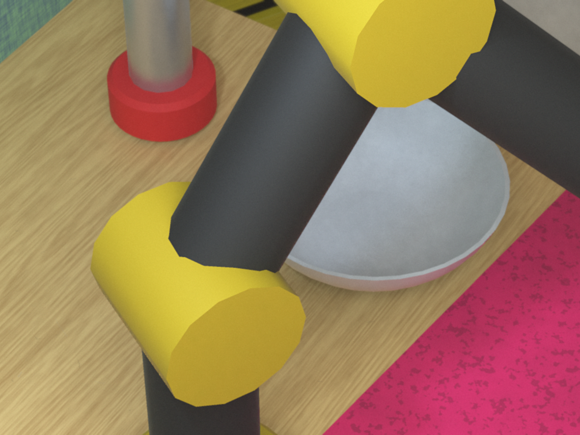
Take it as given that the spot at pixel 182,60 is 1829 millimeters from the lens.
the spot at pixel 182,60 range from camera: 1829 millimeters.
